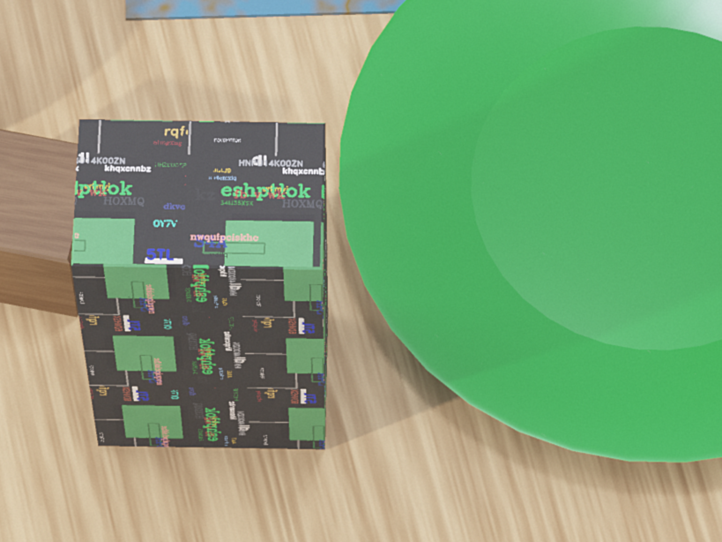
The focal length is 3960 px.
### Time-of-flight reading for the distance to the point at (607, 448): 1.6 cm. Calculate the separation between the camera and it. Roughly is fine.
1.6 cm can't be right. It looks like about 1.6 meters.

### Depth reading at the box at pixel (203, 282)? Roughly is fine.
Approx. 1.5 meters.

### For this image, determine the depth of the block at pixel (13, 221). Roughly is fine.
Approx. 1.6 meters.

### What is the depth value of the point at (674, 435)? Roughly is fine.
Approx. 1.6 meters.

